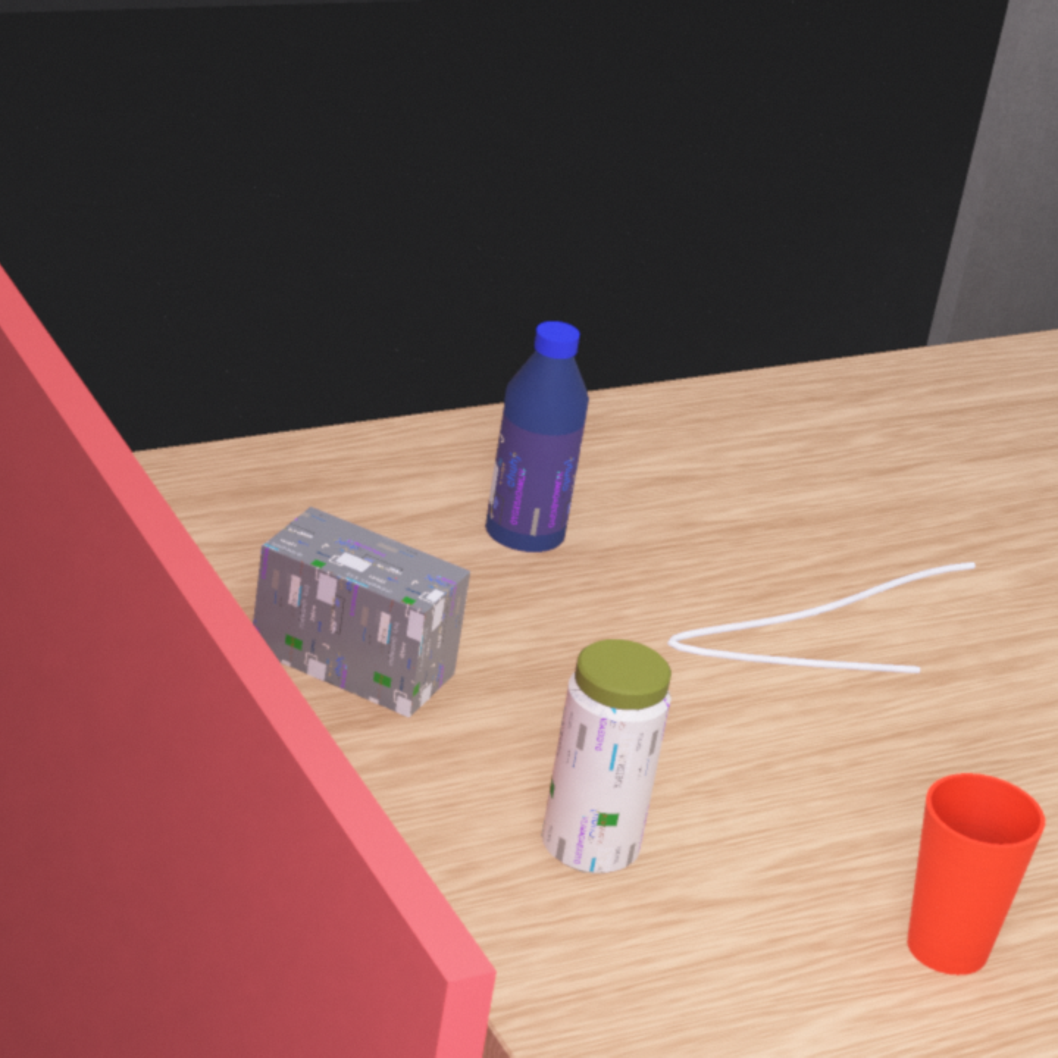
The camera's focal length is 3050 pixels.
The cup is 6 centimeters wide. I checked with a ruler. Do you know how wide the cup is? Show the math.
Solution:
True size ≈ 6.0 cm, as given
Answer: 6.0 cm
